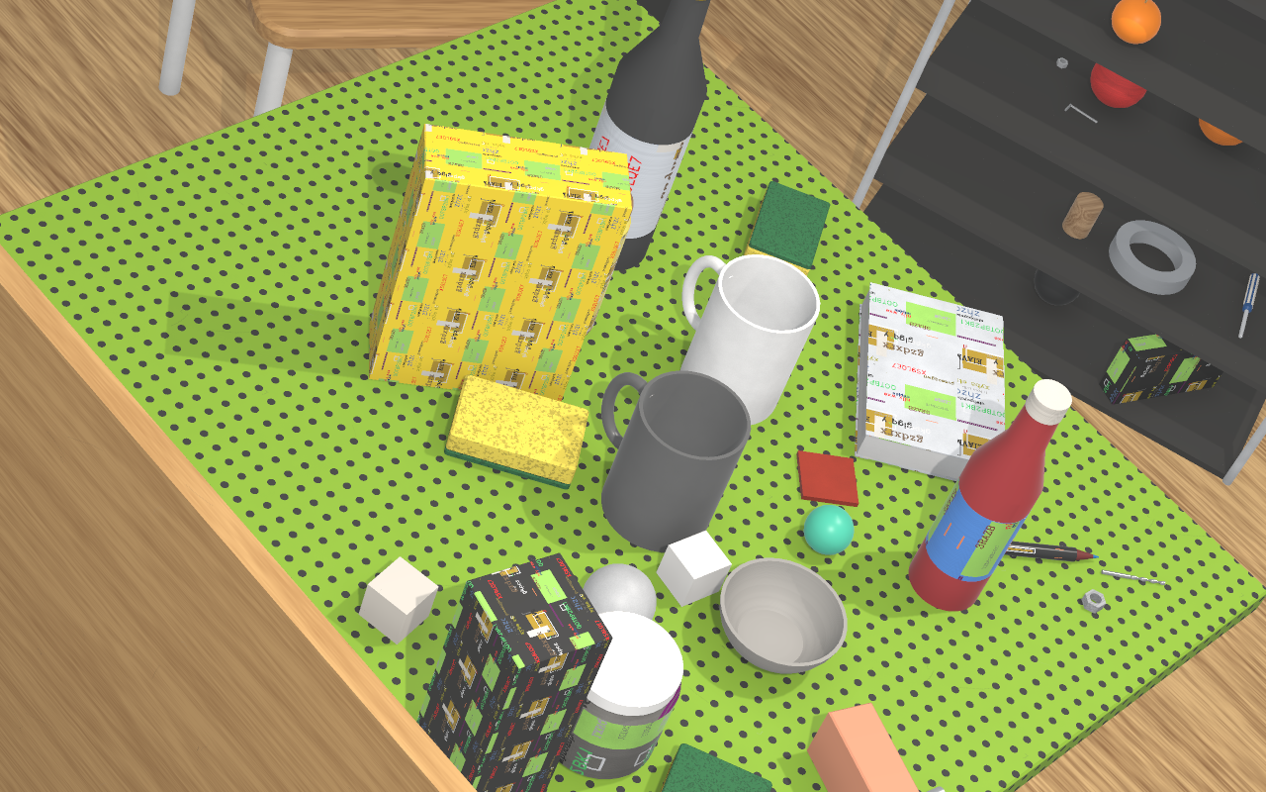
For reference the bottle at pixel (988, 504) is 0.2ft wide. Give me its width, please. 0.2ft
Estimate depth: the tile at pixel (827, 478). 7ft
